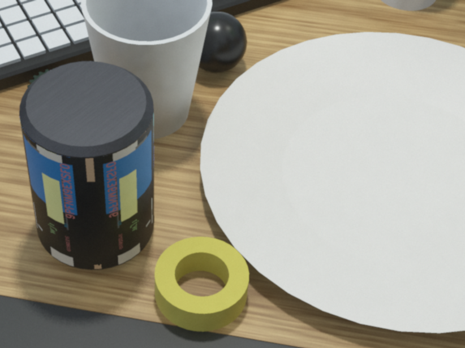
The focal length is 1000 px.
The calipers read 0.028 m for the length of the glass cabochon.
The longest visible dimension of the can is 0.125 m.
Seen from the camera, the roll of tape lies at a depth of 0.575 m.
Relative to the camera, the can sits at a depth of 0.533 m.
